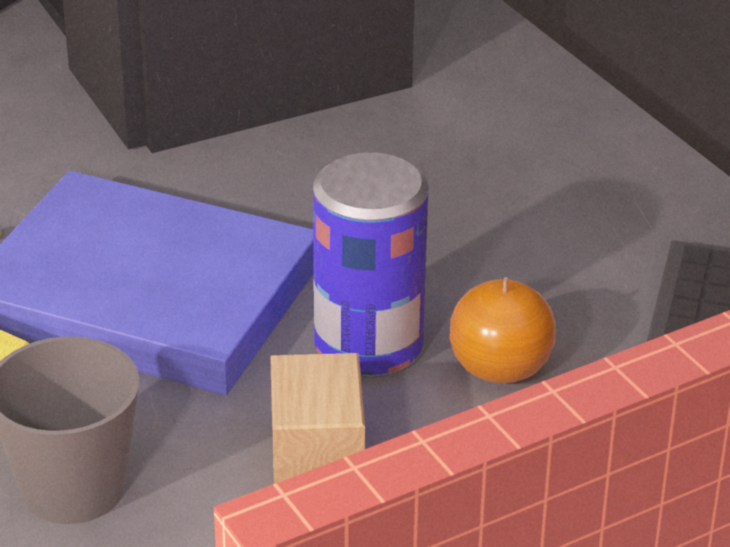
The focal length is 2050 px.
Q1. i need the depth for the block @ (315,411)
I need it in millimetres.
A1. 1112 mm

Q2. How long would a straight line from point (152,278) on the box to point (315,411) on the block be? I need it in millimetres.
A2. 188 mm

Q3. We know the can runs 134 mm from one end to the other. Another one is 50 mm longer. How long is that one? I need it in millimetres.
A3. 184 mm

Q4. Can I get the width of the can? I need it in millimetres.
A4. 65 mm

